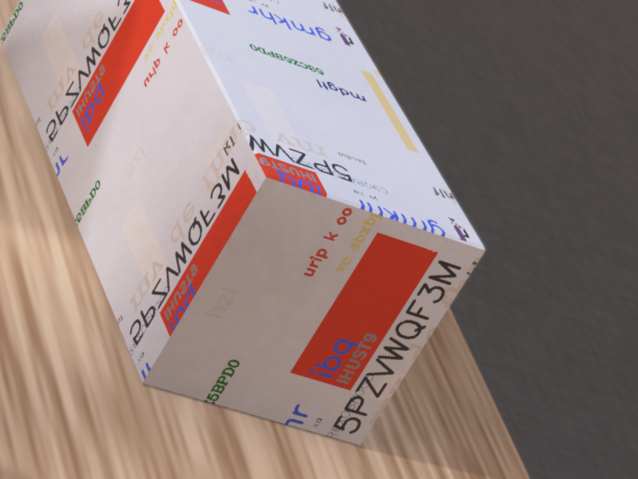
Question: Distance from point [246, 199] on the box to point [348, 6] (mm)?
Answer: In the real scene, point [246, 199] on the box and point [348, 6] are separated by 2568 mm, point to point.

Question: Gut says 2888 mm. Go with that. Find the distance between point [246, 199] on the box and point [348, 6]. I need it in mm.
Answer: Going straight from point [246, 199] on the box to point [348, 6] covers 2568 mm.

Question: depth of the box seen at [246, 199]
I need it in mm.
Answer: The z-distance from the camera to the box seen at [246, 199] is 780 mm.

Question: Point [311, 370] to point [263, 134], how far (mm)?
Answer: From point [311, 370] to point [263, 134] it is 69 mm.

